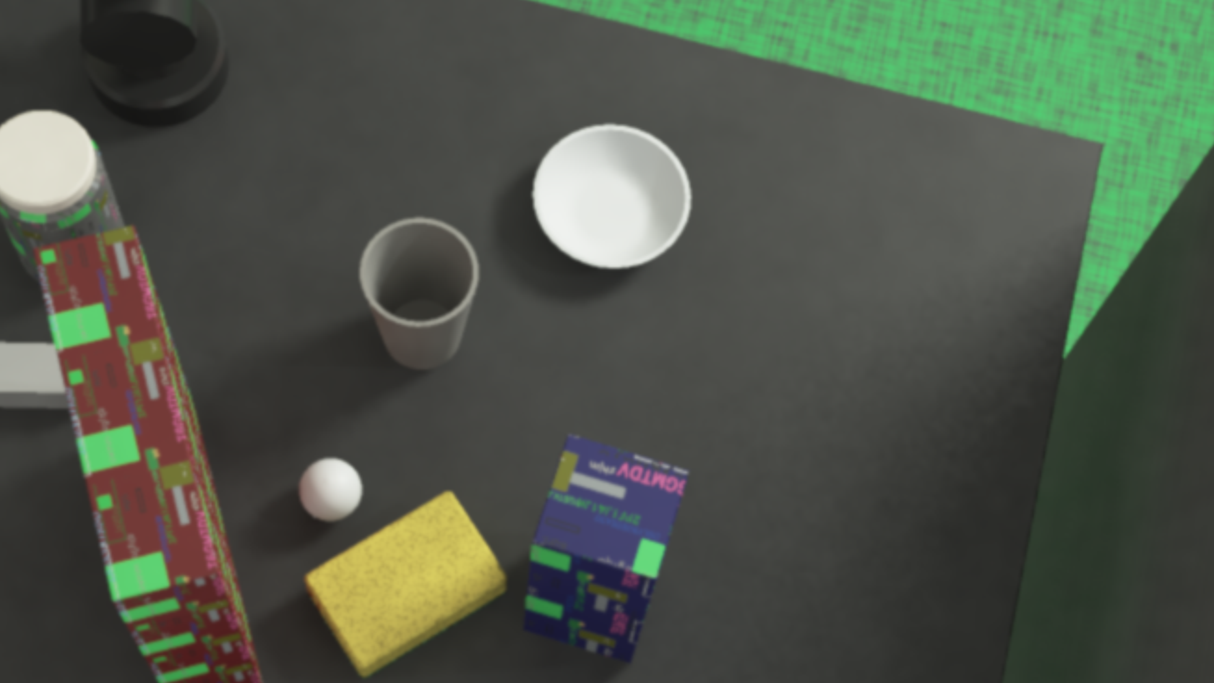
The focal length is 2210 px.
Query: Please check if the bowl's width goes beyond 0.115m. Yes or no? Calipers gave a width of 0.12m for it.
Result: Yes.
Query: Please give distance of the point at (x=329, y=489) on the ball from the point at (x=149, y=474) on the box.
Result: 0.317m
